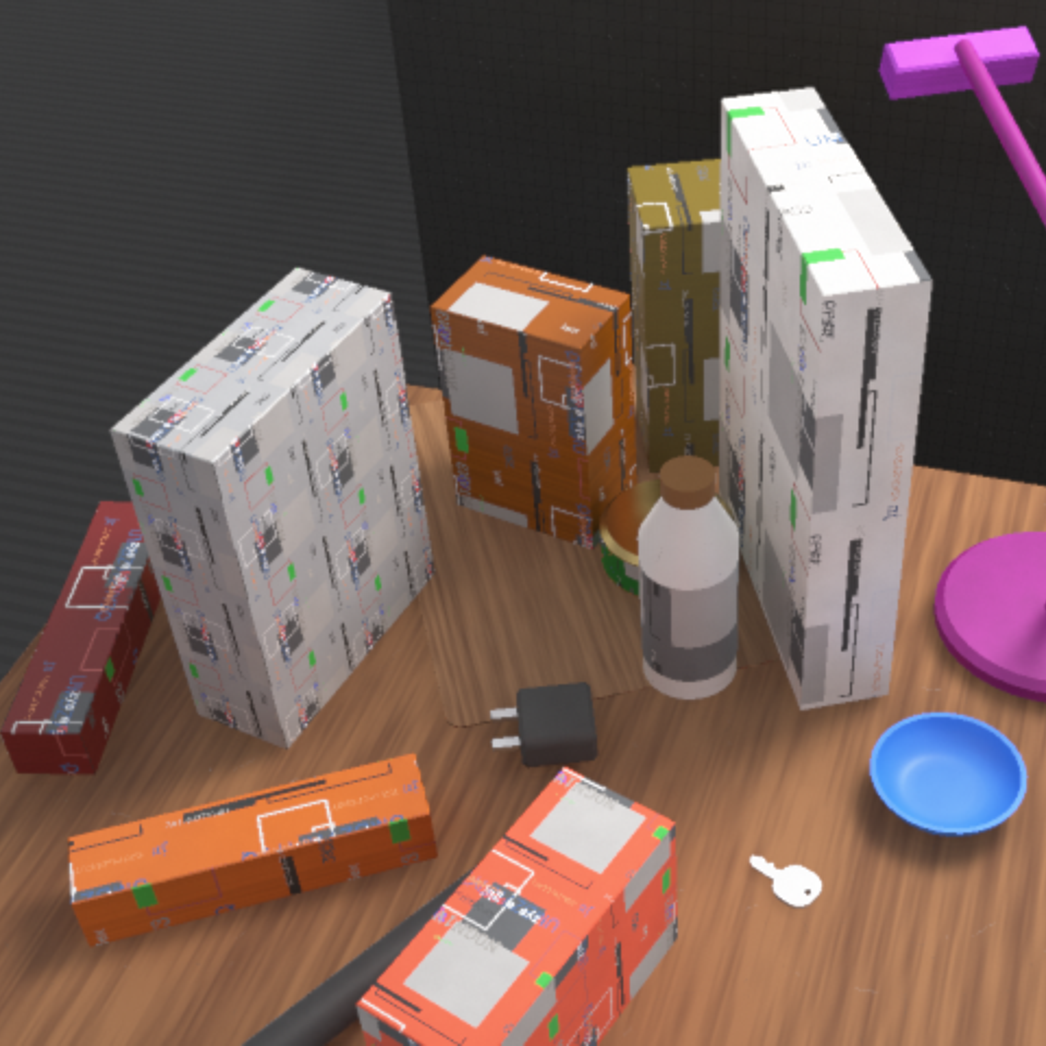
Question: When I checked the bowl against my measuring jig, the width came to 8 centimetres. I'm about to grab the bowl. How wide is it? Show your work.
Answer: Actual span ≈ 8.0 cm (from the question)
There's nothing to calculate: the width is 8.0 cm.
